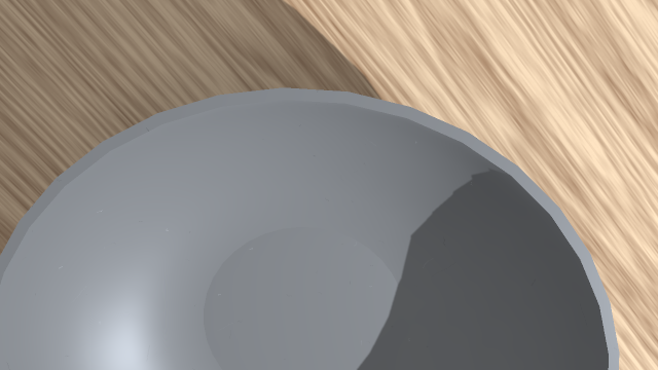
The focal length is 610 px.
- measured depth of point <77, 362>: 20.5 centimeters
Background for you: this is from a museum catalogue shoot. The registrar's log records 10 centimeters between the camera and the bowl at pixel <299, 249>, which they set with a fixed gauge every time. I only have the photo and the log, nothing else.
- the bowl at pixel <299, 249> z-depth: 10 centimeters
